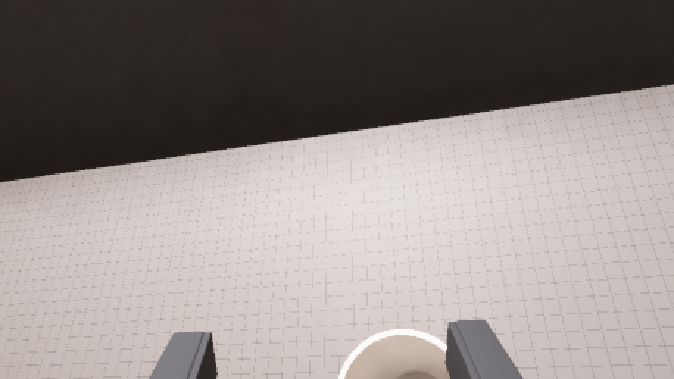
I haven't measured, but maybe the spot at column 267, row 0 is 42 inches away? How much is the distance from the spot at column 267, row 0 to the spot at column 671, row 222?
16.6 inches

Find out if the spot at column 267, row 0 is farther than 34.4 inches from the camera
nope

